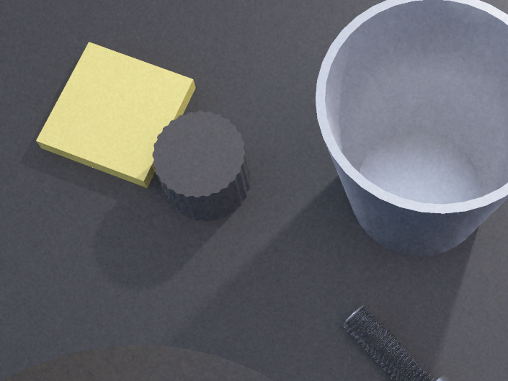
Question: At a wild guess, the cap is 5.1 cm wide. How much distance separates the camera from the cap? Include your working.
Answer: Physical size ≈ 3.3 cm
Endpoints: (160, 181), (245, 150)
Apparent size = √((245 - 160)² + (181 - 150)²) = 90 px
Focal length ≈ 1070 px
Depth = focal length × physical size / apparent size = 1070 × 3.3 / 90 = 39.2 cm
